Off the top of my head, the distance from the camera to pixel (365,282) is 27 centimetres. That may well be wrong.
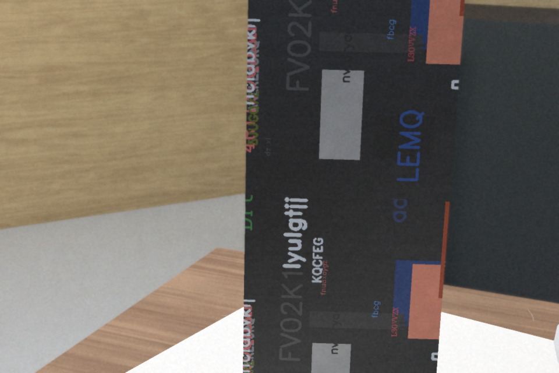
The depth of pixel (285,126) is 31.5 centimetres.
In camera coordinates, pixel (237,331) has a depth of 47.9 centimetres.
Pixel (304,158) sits 31.8 centimetres from the camera.
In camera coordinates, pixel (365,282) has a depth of 32.9 centimetres.
